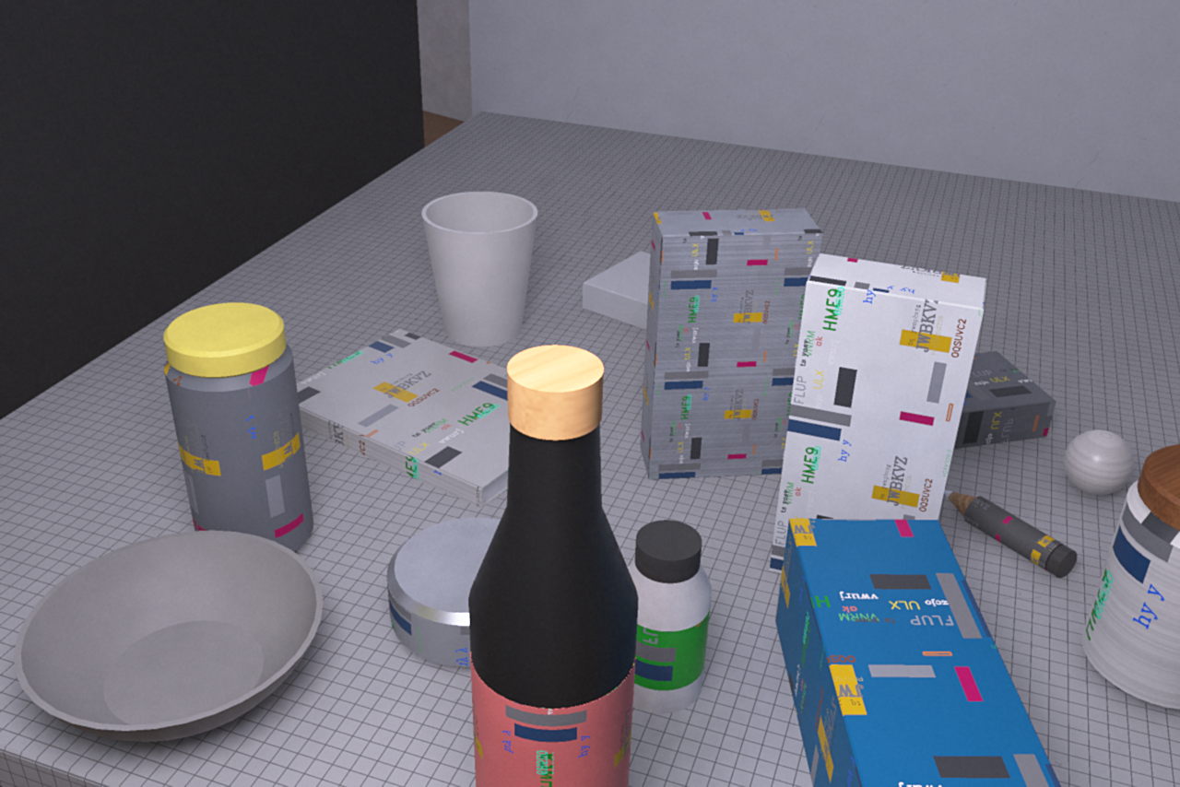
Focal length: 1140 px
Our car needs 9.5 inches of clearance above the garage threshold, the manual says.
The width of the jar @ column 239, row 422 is 2.4 inches.
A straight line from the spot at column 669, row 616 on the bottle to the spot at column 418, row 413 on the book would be 11.4 inches long.
